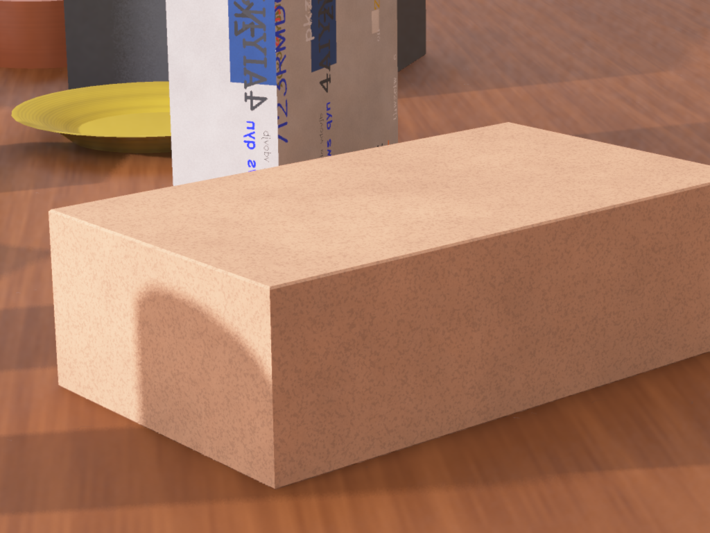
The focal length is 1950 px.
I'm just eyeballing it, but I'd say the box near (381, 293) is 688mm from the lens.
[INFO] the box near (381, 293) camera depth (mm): 643
